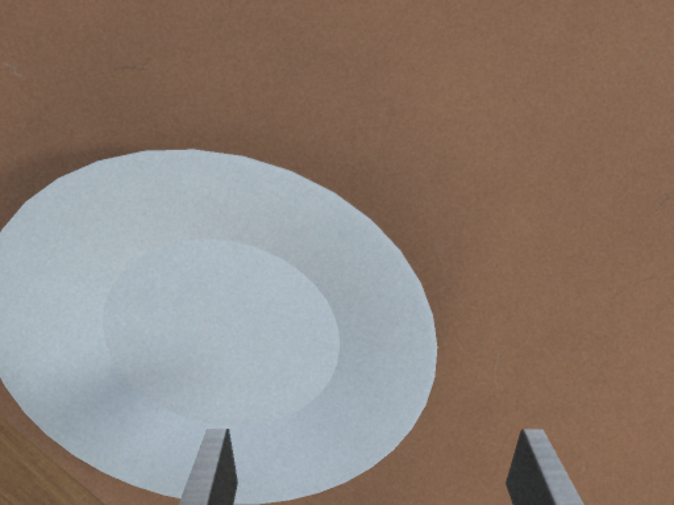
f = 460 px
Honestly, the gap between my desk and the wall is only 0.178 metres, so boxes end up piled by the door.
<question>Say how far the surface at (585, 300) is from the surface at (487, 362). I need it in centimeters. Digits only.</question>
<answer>4.8</answer>
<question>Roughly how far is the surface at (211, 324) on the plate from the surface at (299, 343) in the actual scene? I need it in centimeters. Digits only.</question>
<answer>3.7</answer>
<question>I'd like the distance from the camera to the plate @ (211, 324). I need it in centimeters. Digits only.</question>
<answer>19</answer>
